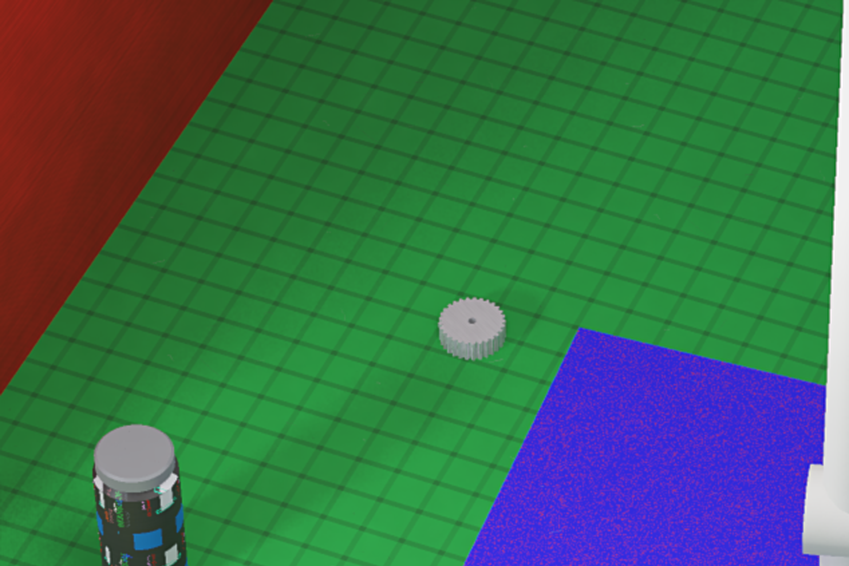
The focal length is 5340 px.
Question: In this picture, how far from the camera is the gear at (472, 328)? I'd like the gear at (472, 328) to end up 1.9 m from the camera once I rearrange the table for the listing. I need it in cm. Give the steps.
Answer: True size ≈ 5.2 cm
Edge pixels: (439, 328), (505, 328)
Apparent size = 505 - 439 = 66 px
Distance = focal length × true size / apparent size = 5340 × 5.2 / 66 = 420.7 cm
